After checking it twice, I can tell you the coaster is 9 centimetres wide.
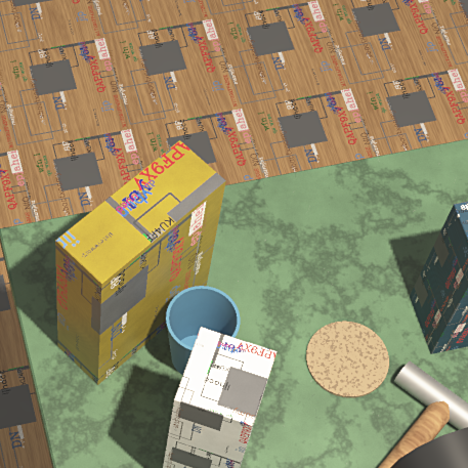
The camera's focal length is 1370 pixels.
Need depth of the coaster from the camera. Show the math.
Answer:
Actual span = 9.0 cm (as stated)
Edges: (306, 359), (388, 359)
Span in pixels = 388 - 306 = 82 px
Depth = focal length · actual span / span in pixels = 1370 · 9.0 / 82 = 150.4 cm
